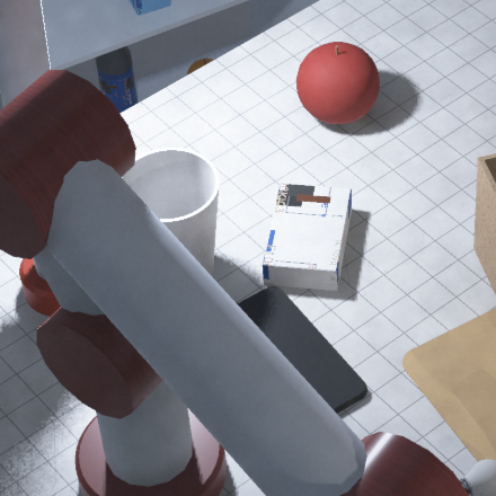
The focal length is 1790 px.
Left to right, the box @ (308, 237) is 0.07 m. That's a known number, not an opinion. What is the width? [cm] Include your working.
True size ≈ 7.0 cm, as given
So the width is 7.0 cm.
